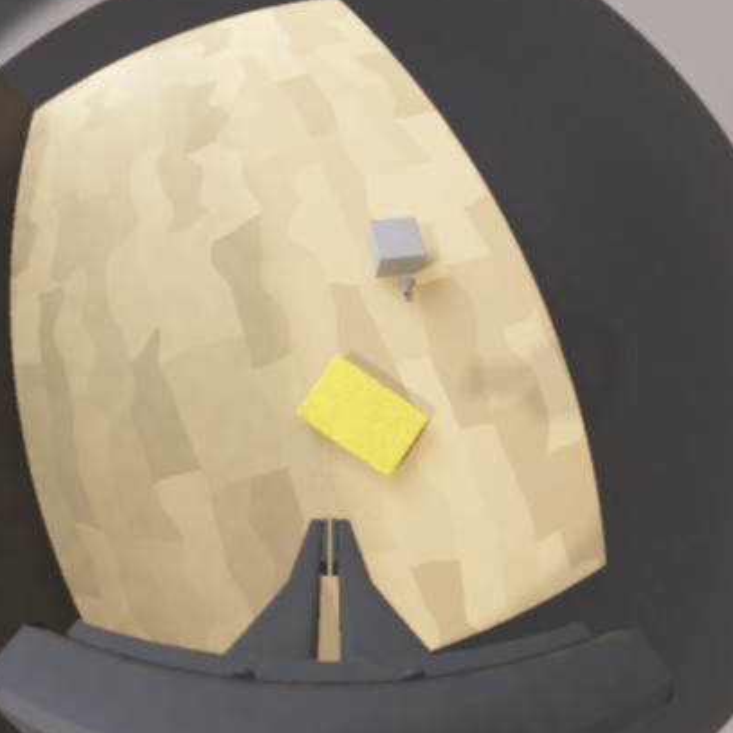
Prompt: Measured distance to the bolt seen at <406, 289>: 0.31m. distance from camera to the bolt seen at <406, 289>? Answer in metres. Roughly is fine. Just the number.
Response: 0.31

